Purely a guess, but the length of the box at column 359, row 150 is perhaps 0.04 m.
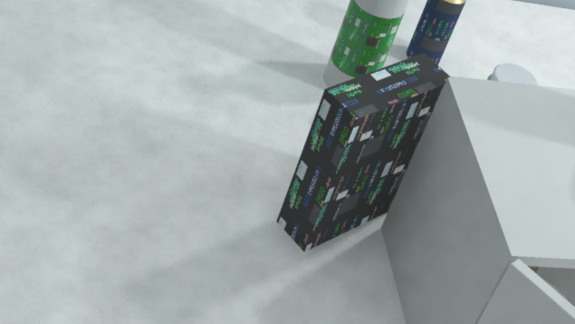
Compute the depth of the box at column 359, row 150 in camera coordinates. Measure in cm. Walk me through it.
Physical size ≈ 25.3 cm
Edge pixels: (309, 249), (398, 62)
Size in pixels = √((398 - 309)² + (249 - 62)²) = 207 px
Focal length ≈ 1200 px
Distance from the camera = focal length · physical size / size in pixels = 1200 · 25.3 / 207 = 146.7 cm
